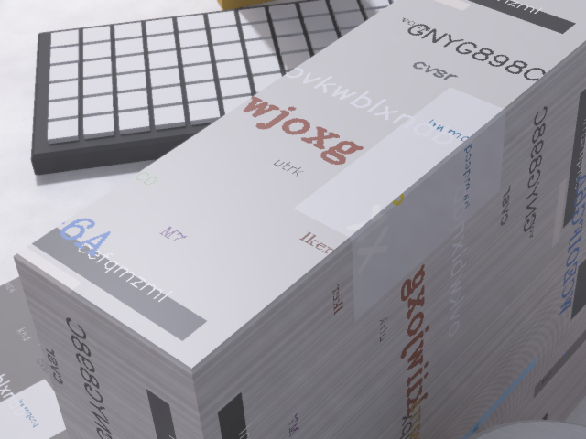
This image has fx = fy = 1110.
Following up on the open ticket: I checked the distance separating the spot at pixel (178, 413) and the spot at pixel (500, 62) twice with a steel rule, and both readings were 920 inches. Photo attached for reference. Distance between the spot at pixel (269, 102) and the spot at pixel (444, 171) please 2.1 inches
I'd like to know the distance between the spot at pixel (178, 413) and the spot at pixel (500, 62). Roughly 5.3 inches. The 920 inches figure must have the wrong number or unit.
